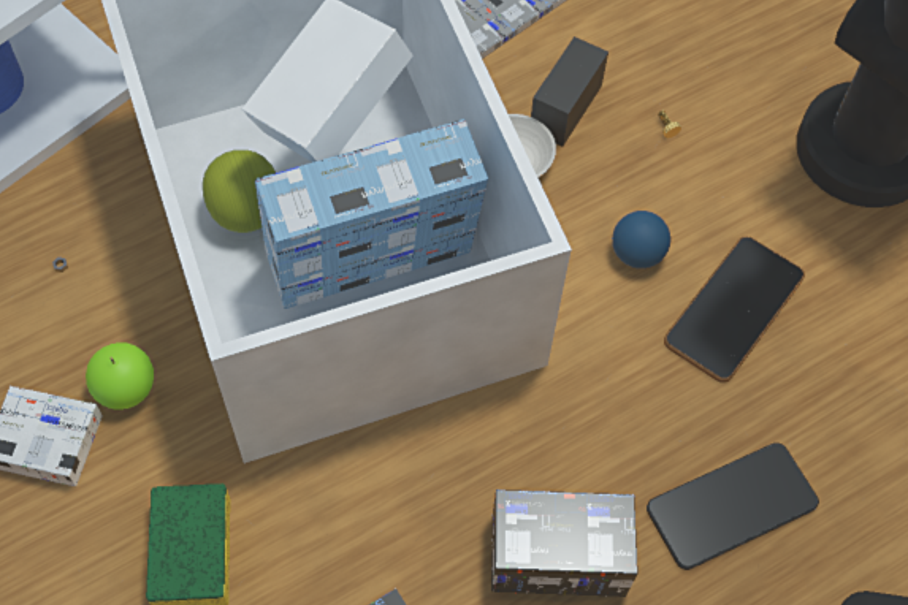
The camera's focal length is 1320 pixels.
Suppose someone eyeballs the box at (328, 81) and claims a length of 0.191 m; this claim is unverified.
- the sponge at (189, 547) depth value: 1.14 m.
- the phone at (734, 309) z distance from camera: 1.279 m.
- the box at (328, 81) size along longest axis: 0.135 m.
